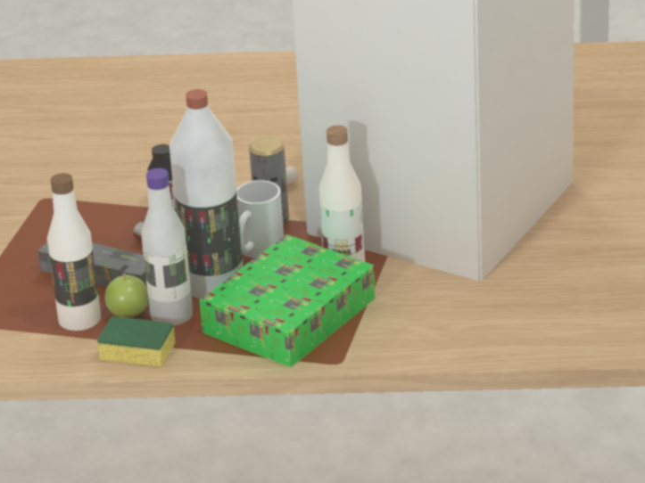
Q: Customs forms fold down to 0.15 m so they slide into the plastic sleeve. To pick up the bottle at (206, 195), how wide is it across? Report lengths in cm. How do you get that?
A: Depth ≈ 297.6 cm
Edges: (175, 196), (235, 190)
Apparent size = sqrt((235 - 175)^2 + (196 - 190)^2) = 60 px
Focal length ≈ 2130 px
Real size = depth * apparent size / focal length = 297.6 * 60 / 2130 = 8.4 cm
